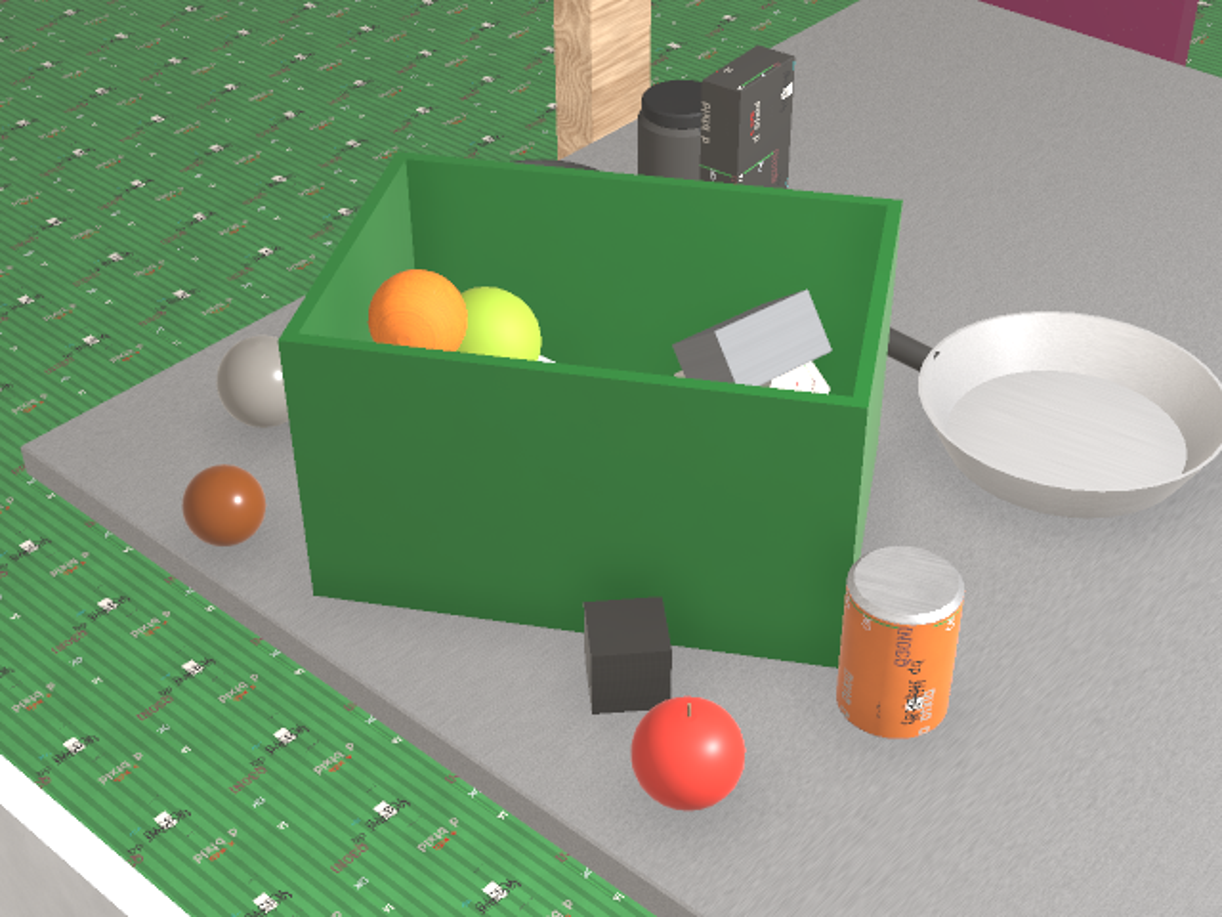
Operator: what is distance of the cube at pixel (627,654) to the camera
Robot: 119.4 centimeters
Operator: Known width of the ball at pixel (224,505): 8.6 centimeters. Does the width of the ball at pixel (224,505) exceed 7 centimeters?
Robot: yes
